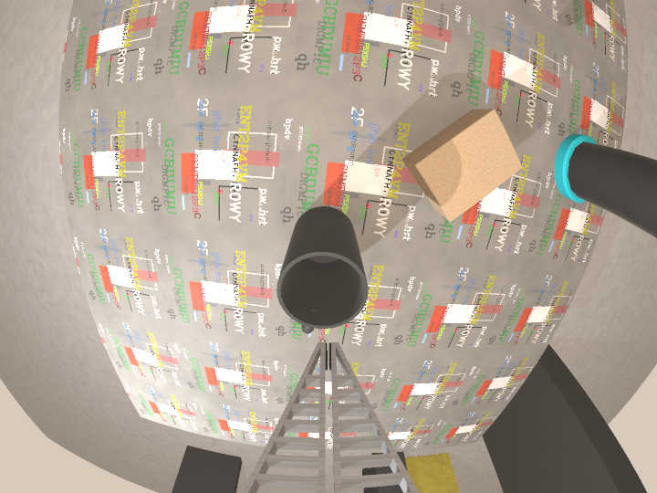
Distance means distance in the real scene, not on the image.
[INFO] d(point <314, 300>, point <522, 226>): 276 mm.
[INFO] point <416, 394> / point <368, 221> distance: 322 mm.
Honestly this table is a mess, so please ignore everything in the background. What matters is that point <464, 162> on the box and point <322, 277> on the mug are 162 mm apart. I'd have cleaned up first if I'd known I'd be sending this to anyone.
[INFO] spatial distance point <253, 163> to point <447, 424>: 539 mm.
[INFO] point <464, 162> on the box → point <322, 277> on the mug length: 162 mm.
